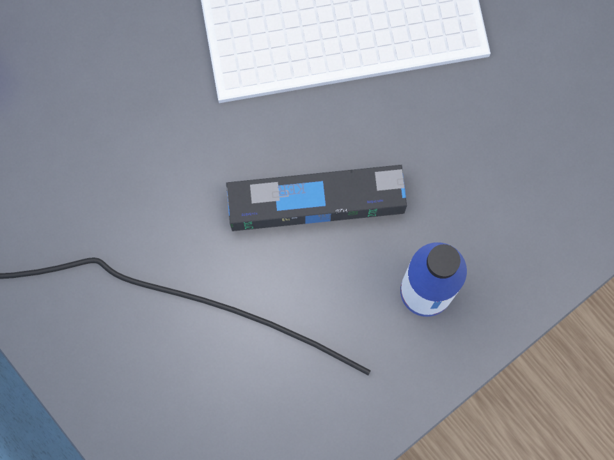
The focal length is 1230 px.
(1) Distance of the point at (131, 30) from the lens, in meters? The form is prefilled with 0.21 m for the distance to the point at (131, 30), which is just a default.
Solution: Relative to the camera, the point at (131, 30) sits at a depth of 1.365 m.
